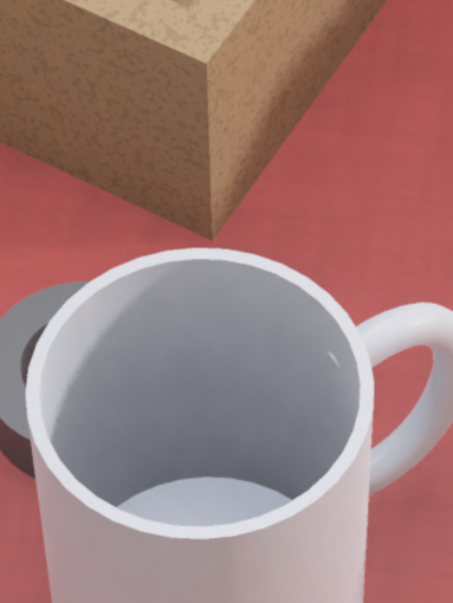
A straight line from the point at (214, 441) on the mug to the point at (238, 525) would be 10.6 centimetres long.
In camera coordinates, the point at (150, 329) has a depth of 68.9 centimetres.
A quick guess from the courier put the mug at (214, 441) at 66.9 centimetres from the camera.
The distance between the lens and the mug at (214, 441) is 73.4 centimetres.
